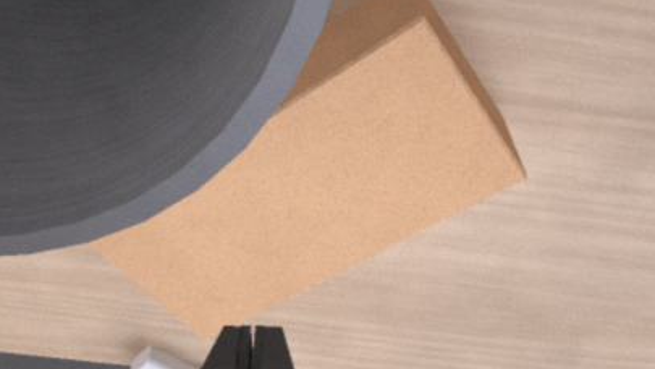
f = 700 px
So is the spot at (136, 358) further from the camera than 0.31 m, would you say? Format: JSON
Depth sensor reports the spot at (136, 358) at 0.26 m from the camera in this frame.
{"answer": false}
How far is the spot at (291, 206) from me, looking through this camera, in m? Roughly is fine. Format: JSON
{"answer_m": 0.18}
